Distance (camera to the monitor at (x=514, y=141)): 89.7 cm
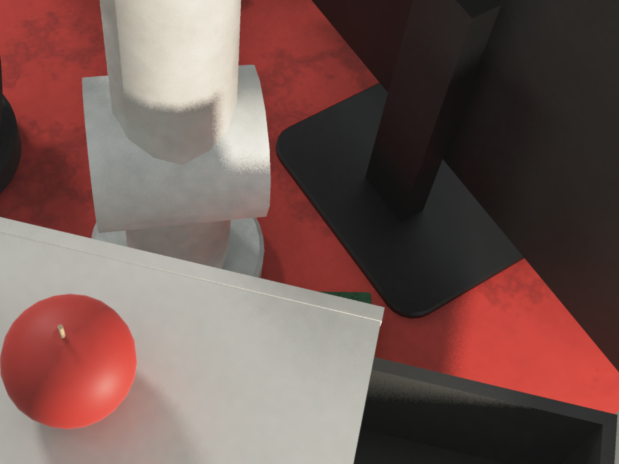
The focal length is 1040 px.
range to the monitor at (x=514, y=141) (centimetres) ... 89.7
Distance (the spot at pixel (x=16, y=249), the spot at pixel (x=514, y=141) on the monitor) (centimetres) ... 43.9
